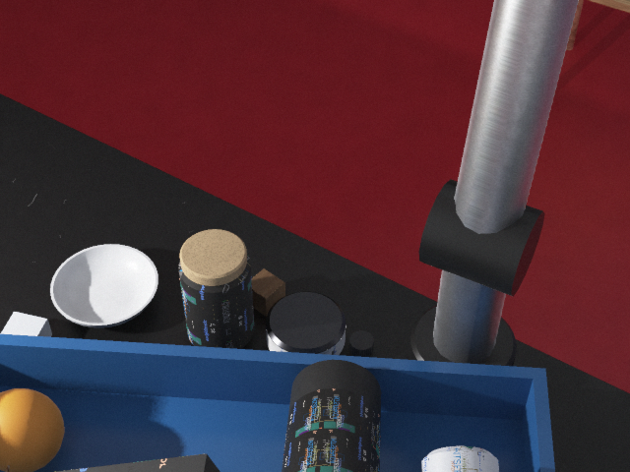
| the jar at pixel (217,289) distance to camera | 102.7 cm |
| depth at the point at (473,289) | 97.5 cm |
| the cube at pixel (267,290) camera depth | 113 cm |
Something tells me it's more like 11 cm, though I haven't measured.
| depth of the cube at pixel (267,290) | 113 cm |
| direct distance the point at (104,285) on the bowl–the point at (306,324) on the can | 24.4 cm |
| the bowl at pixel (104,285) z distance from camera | 117.1 cm |
